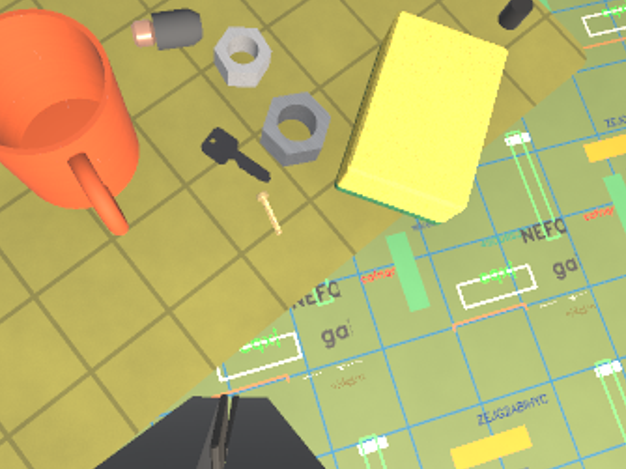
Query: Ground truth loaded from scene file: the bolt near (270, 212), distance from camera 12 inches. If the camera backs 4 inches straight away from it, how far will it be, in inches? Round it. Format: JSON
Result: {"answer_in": 16}
